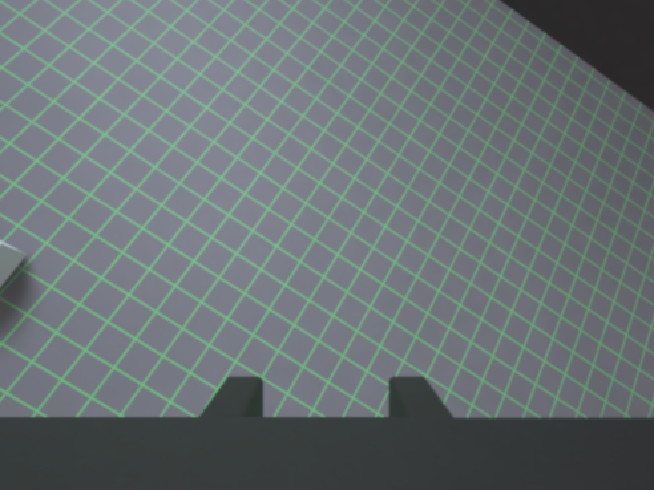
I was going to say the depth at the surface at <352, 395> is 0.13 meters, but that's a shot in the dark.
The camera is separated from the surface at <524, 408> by 0.167 meters.
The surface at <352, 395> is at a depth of 0.152 meters.
